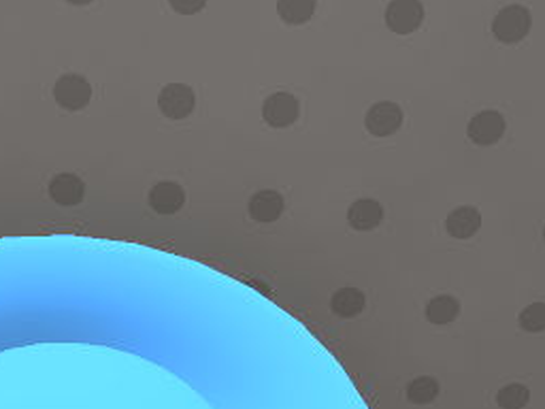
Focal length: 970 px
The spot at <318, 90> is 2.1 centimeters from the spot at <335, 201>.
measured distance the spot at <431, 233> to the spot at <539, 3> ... 4.4 centimeters
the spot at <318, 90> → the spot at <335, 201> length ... 2.1 centimeters
